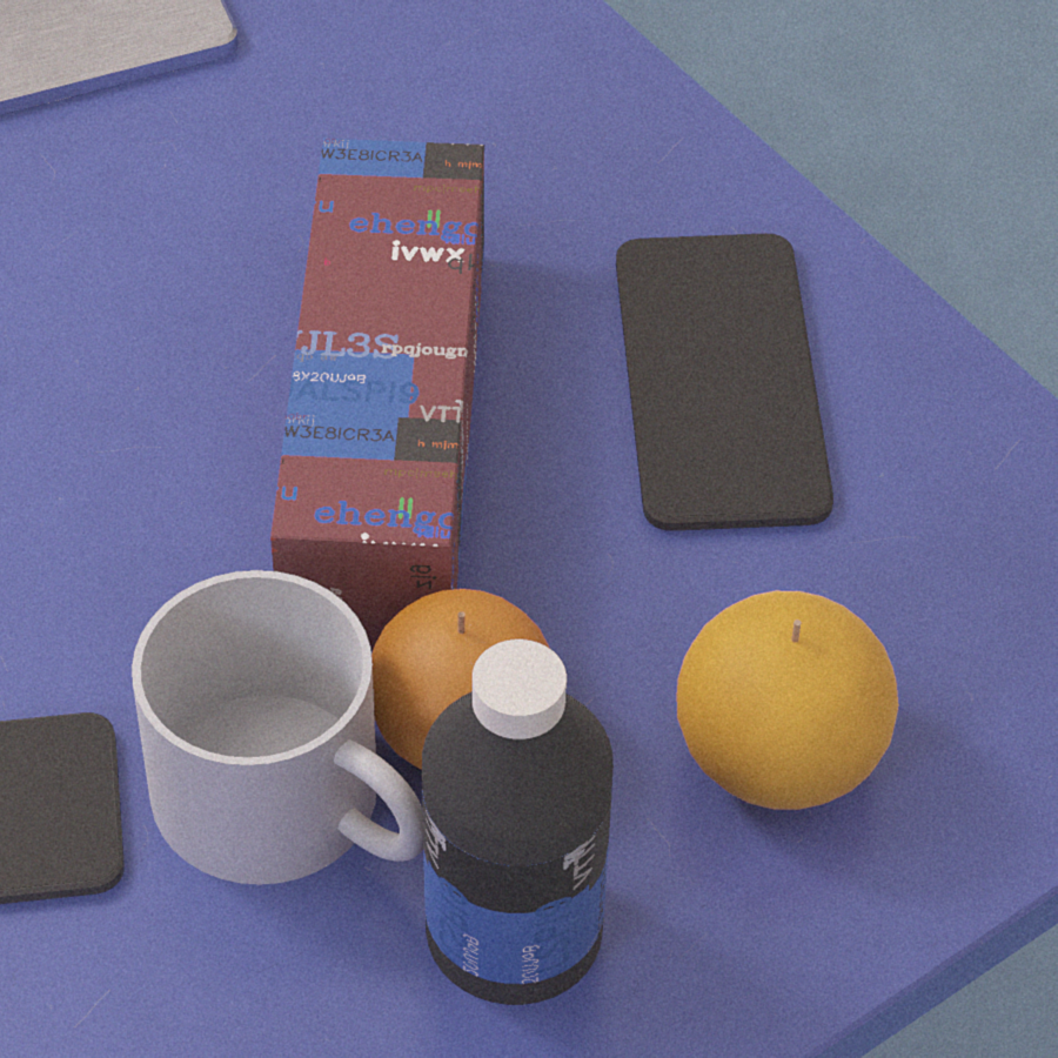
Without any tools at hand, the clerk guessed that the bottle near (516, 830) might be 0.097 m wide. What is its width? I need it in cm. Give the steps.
Distance ≈ 101.1 cm
Edges: (423, 822), (609, 822)
Size in pixels = 609 − 423 = 186 px
Focal length ≈ 3030 px
Real size = distance × size in pixels / focal length = 101.1 × 186 / 3030 = 6.2 cm
